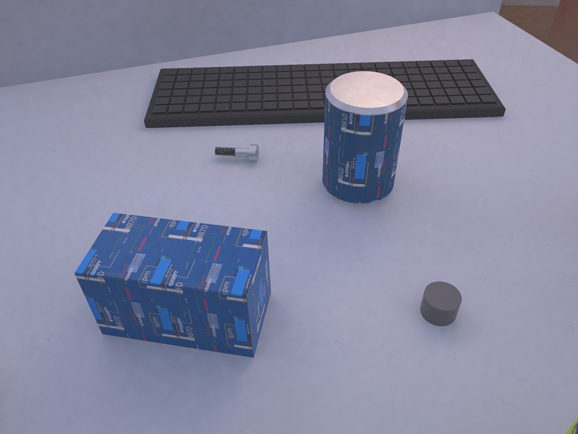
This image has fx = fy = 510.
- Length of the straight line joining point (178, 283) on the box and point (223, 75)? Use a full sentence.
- Going straight from point (178, 283) on the box to point (223, 75) covers 0.406 m.
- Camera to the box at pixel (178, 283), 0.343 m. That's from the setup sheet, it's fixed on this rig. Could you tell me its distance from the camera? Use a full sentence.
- The z-distance from the camera to the box at pixel (178, 283) is 0.343 m.
